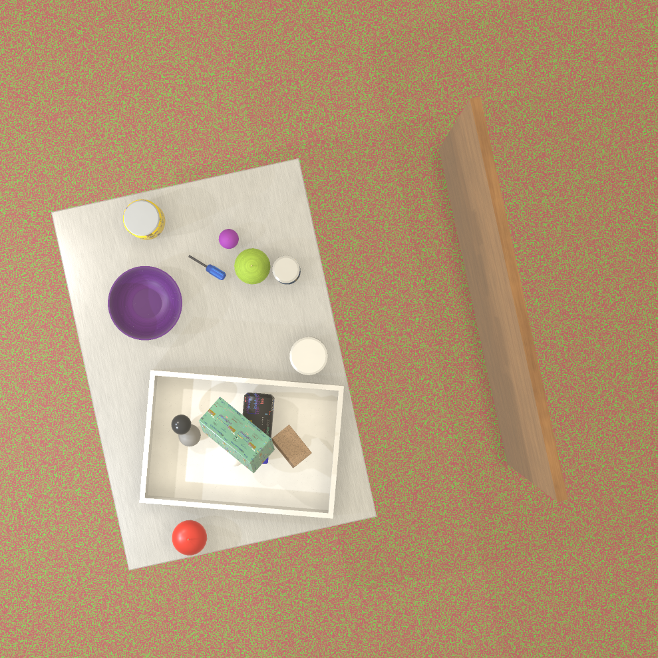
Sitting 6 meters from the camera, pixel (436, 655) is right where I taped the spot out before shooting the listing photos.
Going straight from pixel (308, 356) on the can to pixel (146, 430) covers 0.41 meters.
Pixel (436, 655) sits 6 meters from the camera.
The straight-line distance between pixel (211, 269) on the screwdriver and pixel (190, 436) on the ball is 0.39 meters.
